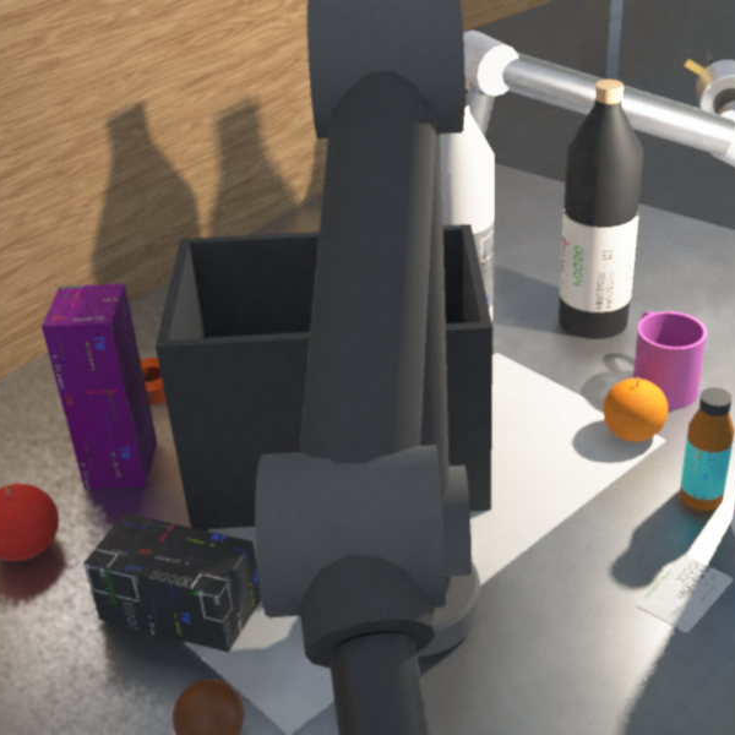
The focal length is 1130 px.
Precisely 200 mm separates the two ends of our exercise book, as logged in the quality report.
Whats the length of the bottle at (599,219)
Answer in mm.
About 317 mm.

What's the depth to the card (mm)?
1052 mm, roughly.

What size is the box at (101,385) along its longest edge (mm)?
It's 214 mm long.

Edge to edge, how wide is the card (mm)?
Around 53 mm, I'd say.

